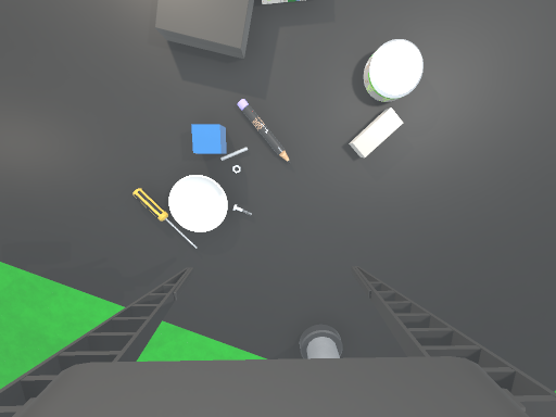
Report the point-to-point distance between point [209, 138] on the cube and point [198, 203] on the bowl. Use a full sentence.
As the crow flies, point [209, 138] on the cube to point [198, 203] on the bowl is 0.13 meters.
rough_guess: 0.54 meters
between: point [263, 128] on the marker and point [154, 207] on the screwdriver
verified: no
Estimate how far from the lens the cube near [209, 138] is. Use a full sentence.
The depth of the cube near [209, 138] is 0.38 meters.
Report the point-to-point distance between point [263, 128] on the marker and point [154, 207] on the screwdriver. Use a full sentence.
A string stretched from point [263, 128] on the marker to point [154, 207] on the screwdriver would measure 0.24 meters.
